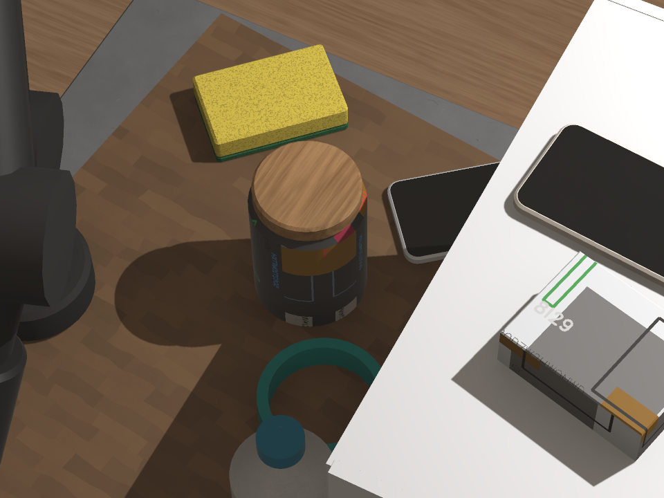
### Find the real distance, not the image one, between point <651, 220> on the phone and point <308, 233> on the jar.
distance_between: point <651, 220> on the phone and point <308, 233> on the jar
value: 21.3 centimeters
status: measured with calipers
21.3 centimeters

